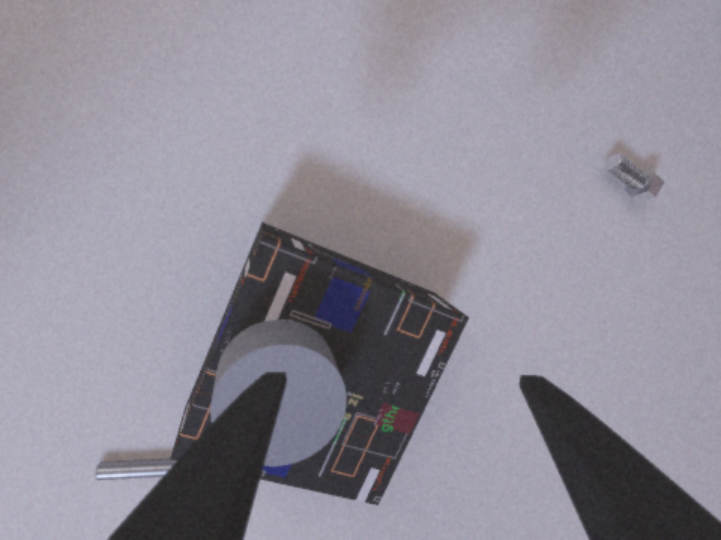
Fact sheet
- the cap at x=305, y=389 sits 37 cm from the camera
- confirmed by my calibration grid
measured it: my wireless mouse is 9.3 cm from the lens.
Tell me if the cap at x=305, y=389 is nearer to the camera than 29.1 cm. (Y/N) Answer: N
